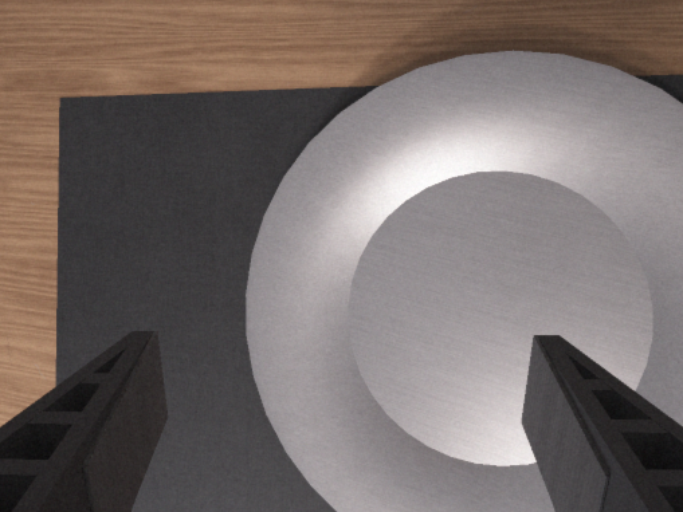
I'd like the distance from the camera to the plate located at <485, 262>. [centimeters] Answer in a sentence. It's about 31.5 centimetres away.
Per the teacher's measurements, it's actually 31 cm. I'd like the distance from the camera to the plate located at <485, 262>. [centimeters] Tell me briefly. Using the given value, 31 centimetres.
